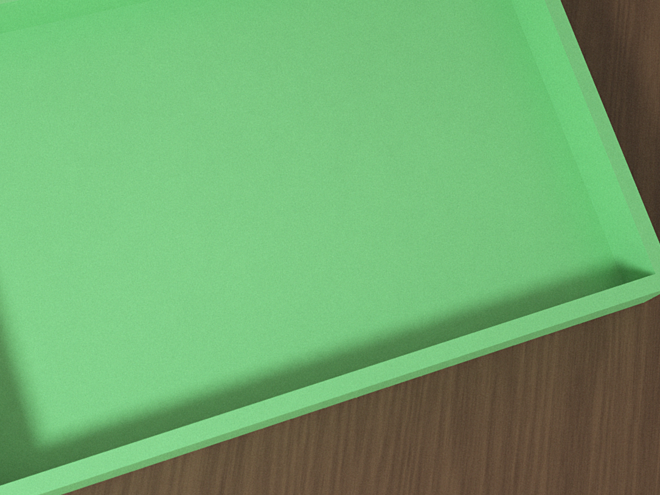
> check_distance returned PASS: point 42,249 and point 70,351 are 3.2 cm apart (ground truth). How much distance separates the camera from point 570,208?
43.4 cm
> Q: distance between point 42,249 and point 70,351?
3.2 cm
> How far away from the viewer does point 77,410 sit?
38 cm
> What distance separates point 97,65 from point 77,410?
10.7 cm
